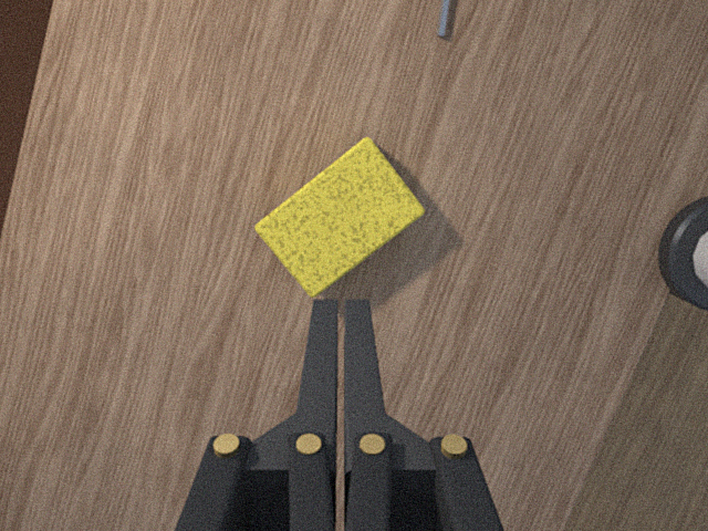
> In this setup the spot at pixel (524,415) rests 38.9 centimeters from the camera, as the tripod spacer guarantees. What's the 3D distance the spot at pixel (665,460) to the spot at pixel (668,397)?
9.9 centimeters
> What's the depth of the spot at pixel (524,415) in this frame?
38.9 centimeters
